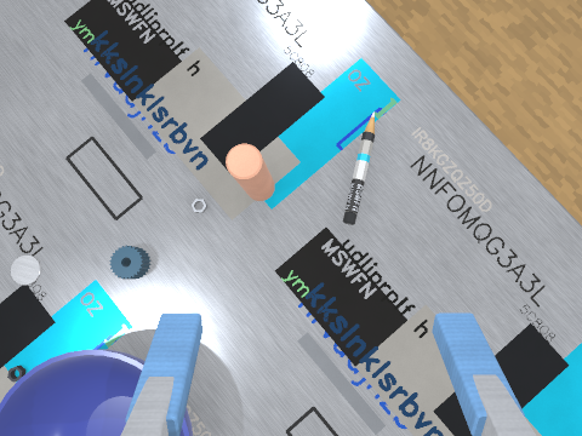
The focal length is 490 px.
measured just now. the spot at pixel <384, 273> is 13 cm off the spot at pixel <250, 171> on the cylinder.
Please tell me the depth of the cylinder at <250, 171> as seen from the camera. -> 28.3 cm
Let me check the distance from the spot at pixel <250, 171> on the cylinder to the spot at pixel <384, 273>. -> 13 cm
